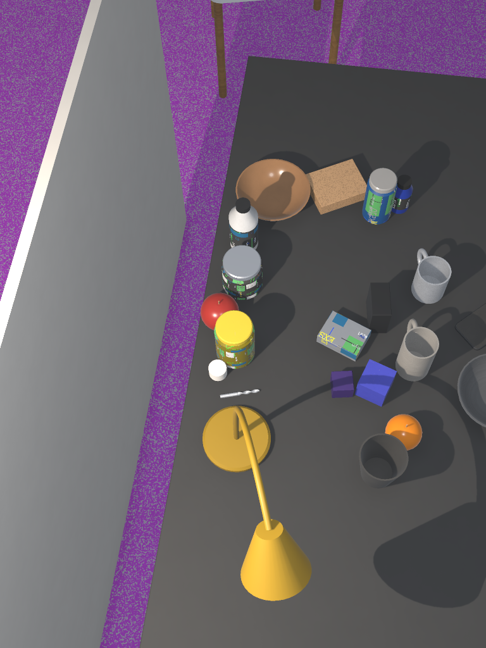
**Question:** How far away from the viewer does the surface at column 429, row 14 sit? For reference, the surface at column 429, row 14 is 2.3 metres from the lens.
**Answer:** 2.3 metres

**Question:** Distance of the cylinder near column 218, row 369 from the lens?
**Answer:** 1.22 metres

